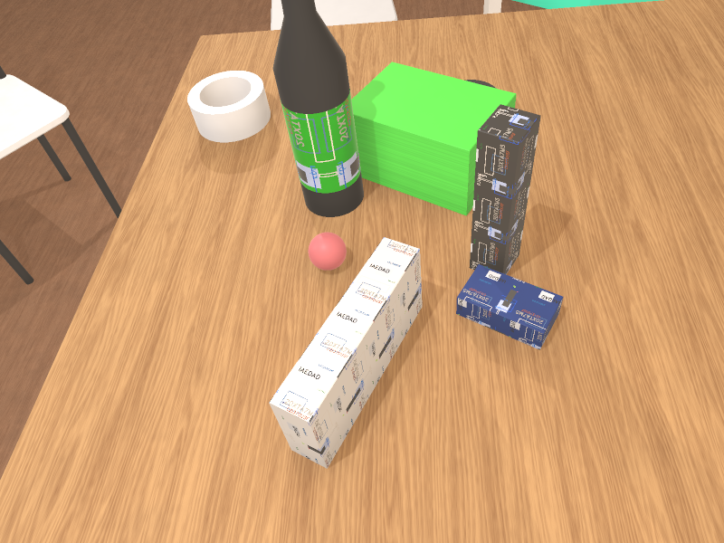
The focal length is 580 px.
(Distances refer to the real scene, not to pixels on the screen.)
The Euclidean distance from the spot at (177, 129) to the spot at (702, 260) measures 71.6 centimetres.
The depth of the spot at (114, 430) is 55.5 centimetres.
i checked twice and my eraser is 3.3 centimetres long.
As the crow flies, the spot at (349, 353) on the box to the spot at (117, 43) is 313.9 centimetres.
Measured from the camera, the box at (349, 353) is 47.4 centimetres away.
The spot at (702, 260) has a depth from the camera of 61.3 centimetres.
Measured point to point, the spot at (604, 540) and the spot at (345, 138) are 45.3 centimetres apart.
